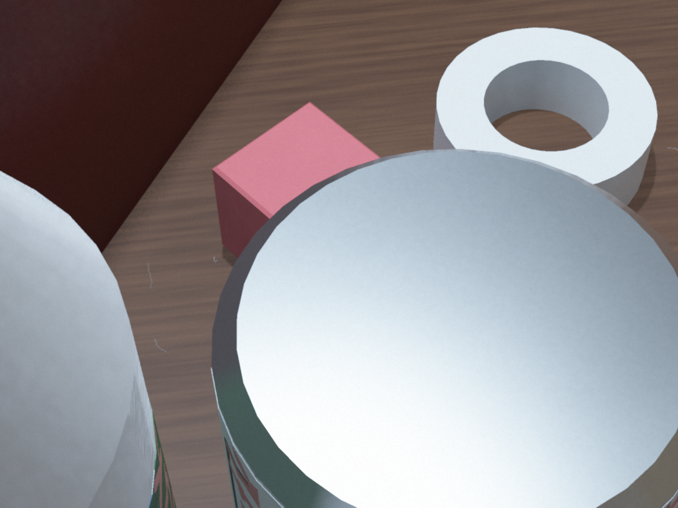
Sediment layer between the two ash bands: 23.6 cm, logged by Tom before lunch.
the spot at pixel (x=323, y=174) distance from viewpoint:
31.1 cm
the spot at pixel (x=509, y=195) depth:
20.6 cm
